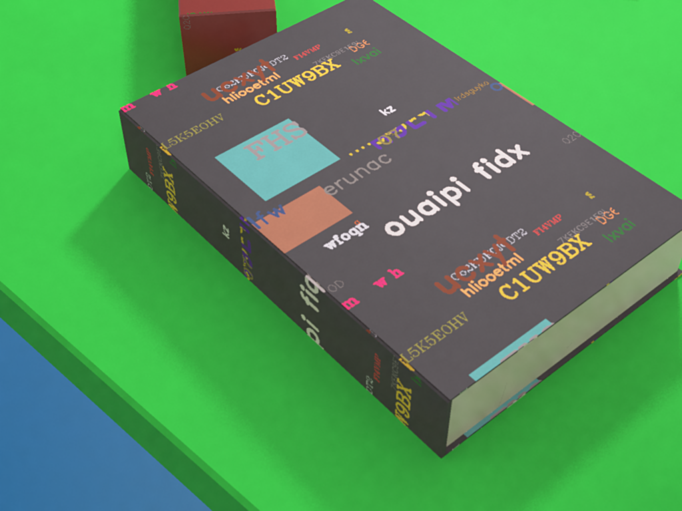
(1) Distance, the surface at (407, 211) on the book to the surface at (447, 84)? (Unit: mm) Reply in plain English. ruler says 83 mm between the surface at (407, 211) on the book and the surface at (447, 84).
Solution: 83 mm
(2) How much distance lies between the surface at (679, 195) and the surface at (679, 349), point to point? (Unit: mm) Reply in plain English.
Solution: 89 mm
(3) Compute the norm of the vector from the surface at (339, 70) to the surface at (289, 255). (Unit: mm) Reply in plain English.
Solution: 116 mm
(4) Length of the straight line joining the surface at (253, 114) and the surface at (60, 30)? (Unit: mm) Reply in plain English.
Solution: 158 mm
